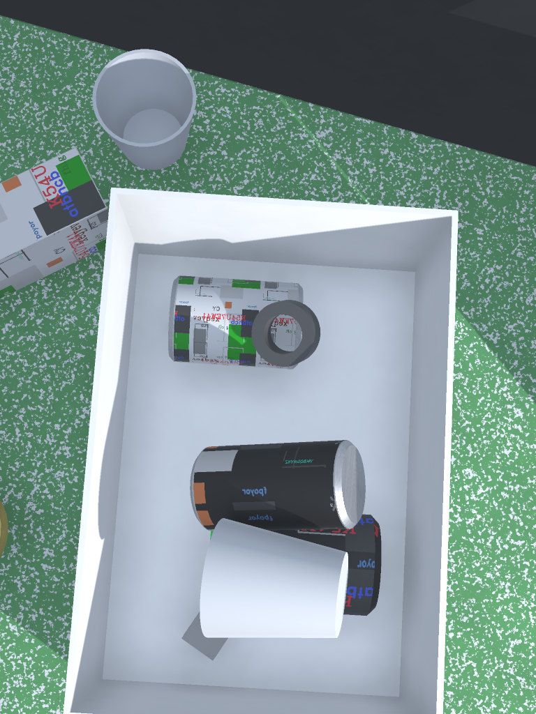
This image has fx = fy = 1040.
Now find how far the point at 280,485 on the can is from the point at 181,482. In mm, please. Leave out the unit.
166
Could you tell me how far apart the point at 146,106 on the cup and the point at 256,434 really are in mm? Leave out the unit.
318
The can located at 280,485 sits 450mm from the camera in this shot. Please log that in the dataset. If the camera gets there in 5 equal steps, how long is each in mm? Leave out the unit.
90
